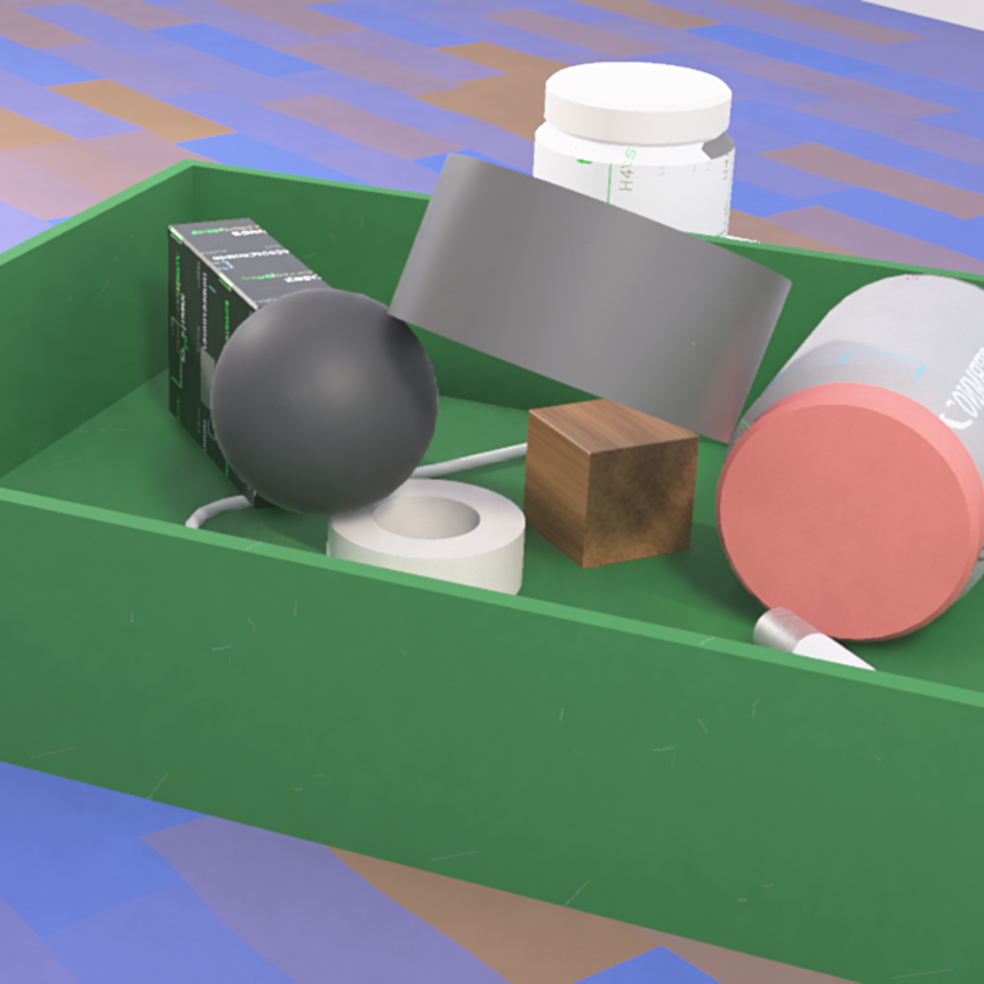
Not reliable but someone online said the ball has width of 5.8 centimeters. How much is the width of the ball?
~6.5 centimeters
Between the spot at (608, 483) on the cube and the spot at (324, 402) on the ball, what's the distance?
~10.4 centimeters
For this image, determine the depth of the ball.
~68.2 centimeters
